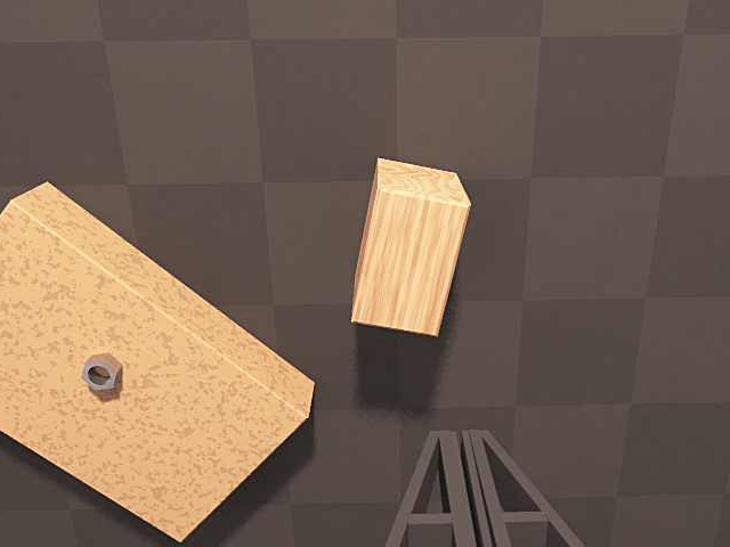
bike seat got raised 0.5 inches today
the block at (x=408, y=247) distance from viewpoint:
9.1 inches
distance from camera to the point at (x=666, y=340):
11.7 inches
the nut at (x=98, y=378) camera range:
10.7 inches
